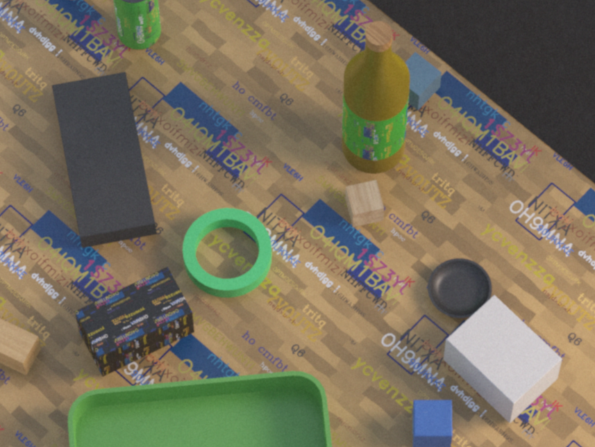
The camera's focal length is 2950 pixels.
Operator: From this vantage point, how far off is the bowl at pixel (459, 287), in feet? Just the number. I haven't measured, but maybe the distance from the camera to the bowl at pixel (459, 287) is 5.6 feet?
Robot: 11.4
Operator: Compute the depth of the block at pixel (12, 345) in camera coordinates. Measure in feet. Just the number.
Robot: 11.2
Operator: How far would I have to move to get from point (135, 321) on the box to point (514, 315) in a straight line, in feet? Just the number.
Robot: 1.4
